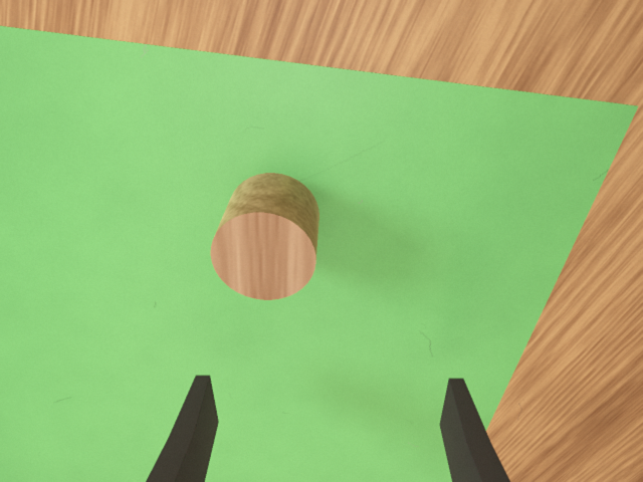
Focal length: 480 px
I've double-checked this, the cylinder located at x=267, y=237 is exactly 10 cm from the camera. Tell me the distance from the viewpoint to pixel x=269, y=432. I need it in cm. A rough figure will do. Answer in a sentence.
Relative to the camera, pixel x=269, y=432 sits at a depth of 17 cm.
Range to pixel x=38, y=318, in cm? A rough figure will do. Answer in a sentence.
The camera sees pixel x=38, y=318 at a depth of 14 cm.
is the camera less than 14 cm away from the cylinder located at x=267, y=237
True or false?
true
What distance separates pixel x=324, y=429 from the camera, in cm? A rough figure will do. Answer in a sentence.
Pixel x=324, y=429 is at a depth of 16 cm.
